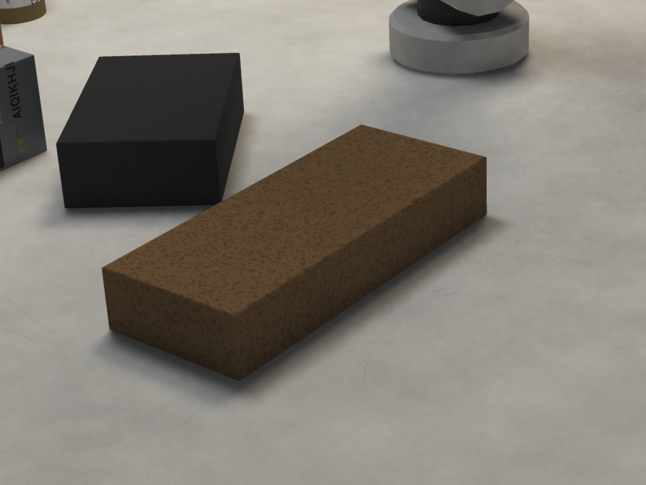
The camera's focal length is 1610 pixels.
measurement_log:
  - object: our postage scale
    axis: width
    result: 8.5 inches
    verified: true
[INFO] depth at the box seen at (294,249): 37.2 inches
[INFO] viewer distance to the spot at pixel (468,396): 34.3 inches
